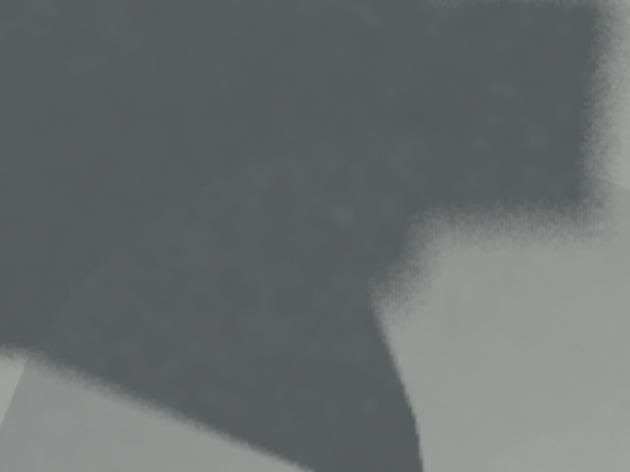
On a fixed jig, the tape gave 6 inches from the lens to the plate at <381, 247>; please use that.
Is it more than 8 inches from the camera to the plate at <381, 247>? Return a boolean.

false

